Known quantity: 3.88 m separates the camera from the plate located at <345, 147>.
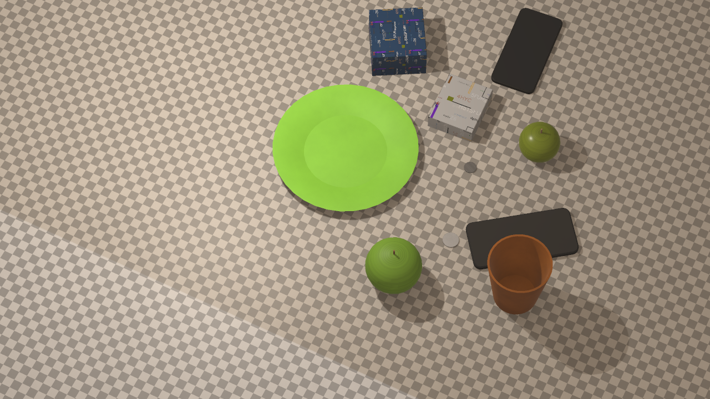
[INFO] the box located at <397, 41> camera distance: 3.92 m
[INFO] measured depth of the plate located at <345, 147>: 3.88 m
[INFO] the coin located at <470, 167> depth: 3.86 m
